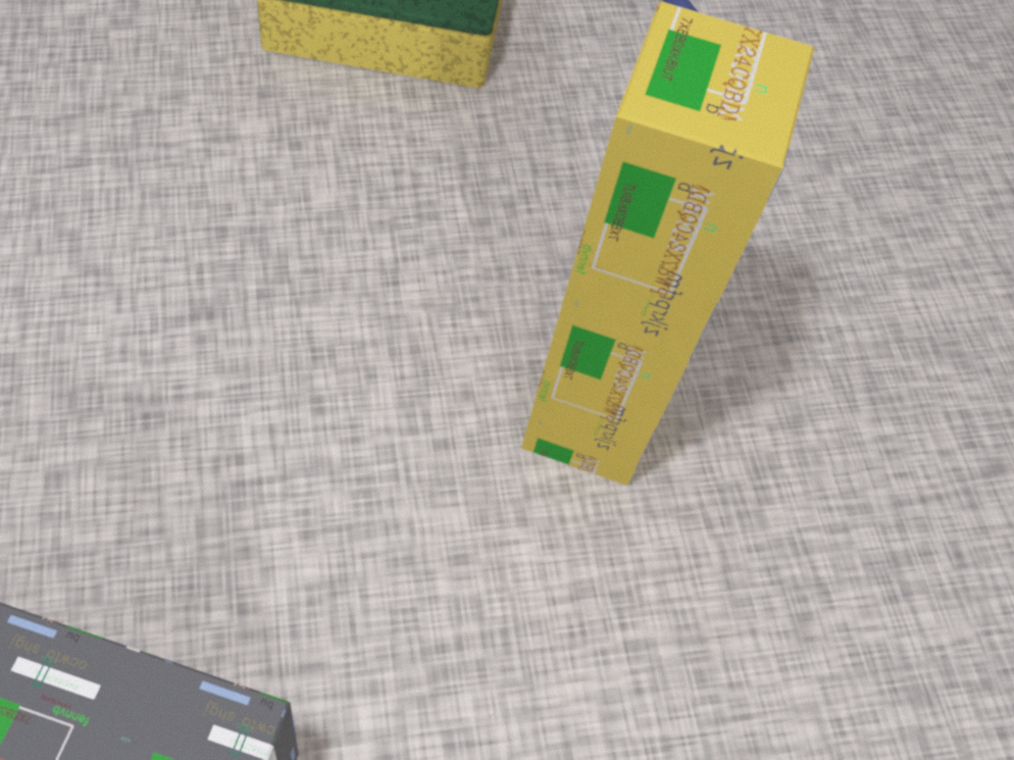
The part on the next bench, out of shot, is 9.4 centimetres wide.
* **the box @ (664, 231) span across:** 4.4 centimetres
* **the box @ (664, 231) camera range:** 32 centimetres
